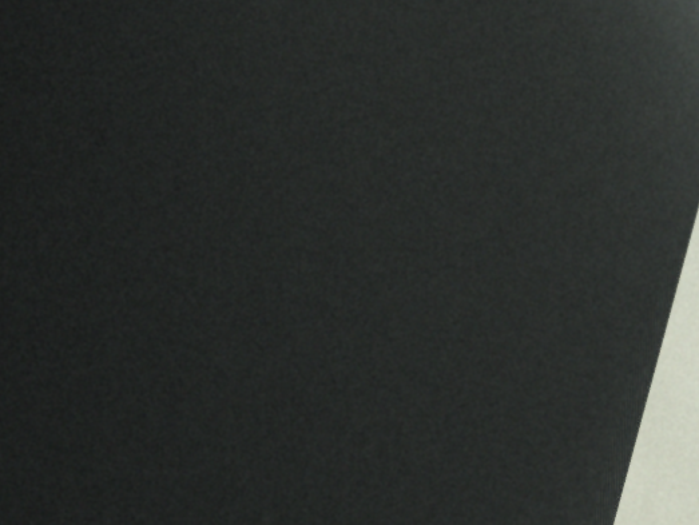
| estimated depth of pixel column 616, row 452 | 8.8 inches |
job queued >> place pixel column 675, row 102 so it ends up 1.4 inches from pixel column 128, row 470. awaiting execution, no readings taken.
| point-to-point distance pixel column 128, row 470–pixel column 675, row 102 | 2 inches |
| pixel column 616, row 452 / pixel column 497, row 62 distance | 2.2 inches |
